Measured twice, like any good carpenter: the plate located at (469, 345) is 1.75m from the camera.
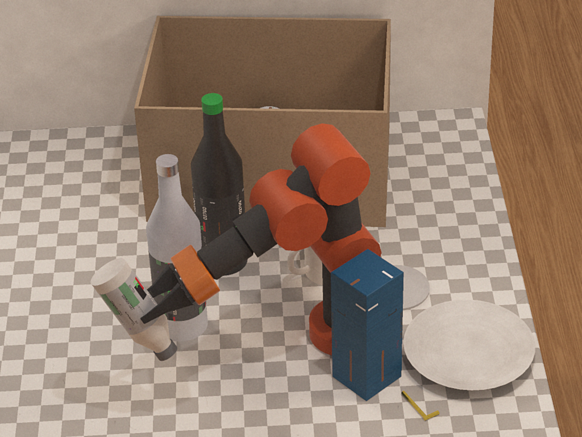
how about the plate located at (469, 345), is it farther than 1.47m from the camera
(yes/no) Yes
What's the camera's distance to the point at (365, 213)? 1.9m
